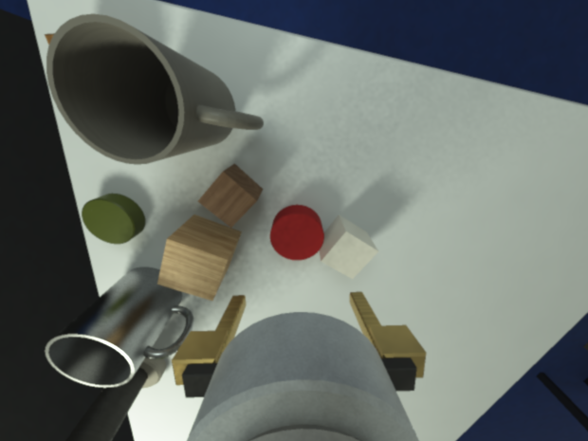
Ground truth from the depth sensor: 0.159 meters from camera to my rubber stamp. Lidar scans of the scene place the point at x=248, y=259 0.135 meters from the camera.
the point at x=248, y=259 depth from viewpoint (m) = 0.135
